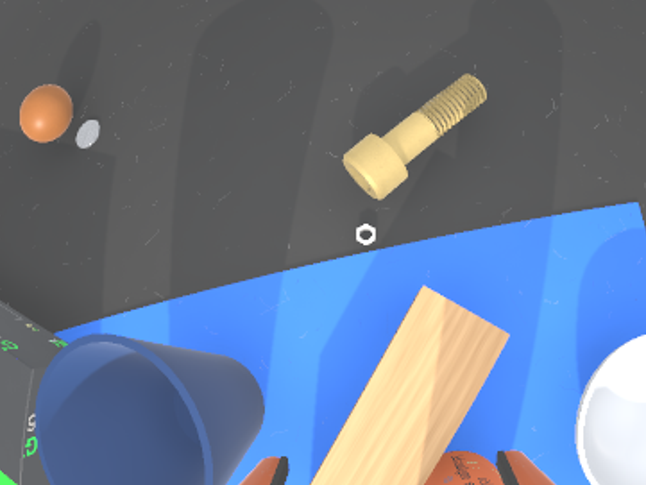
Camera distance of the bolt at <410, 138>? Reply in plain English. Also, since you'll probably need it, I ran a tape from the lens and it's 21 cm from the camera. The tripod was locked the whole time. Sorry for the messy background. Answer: The stated value is 21 cm.
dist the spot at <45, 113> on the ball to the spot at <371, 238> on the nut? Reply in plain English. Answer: I get 23.8 cm.
